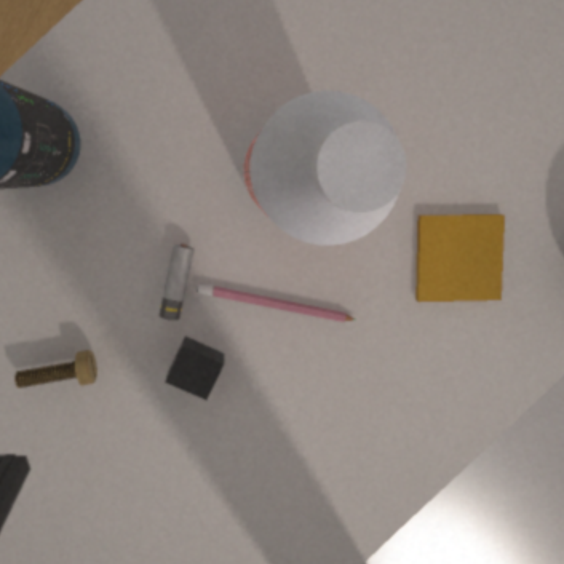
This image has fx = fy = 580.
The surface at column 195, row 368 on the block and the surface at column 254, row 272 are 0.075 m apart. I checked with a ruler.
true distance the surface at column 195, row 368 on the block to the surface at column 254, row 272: 0.075 m
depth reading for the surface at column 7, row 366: 0.399 m
